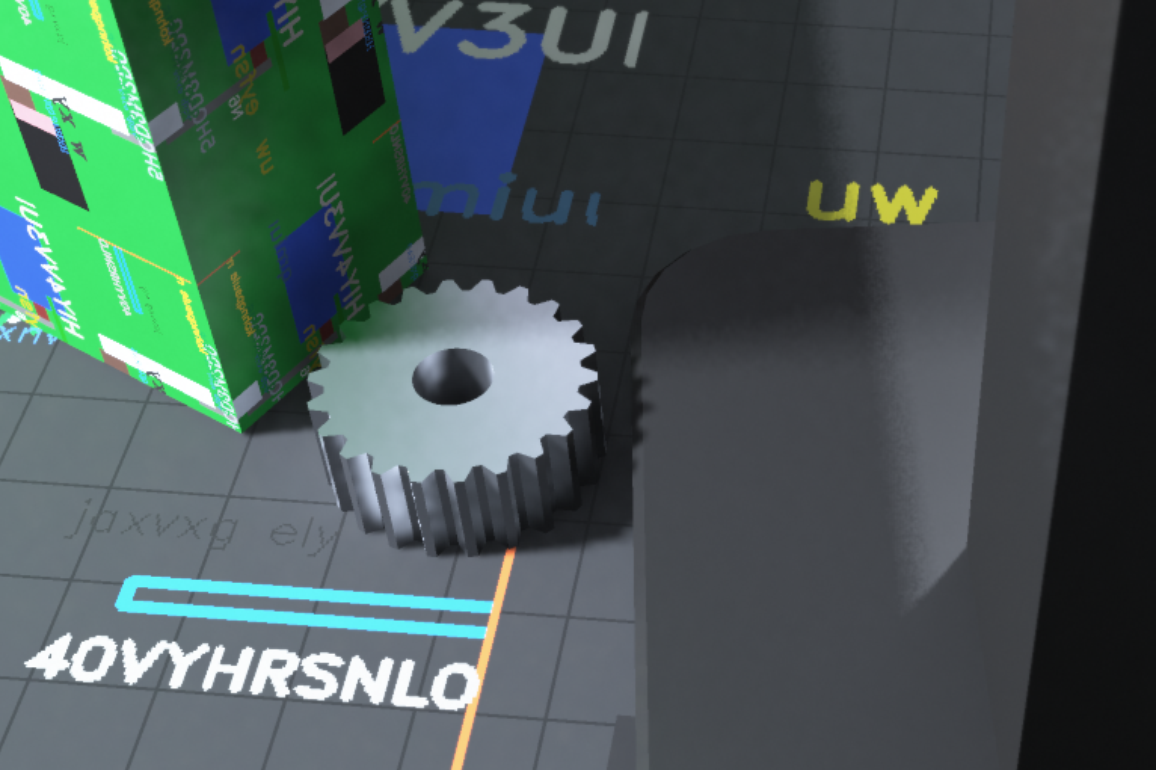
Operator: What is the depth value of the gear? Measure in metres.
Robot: ~0.338 m
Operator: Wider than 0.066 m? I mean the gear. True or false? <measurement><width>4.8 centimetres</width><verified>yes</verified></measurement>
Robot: false
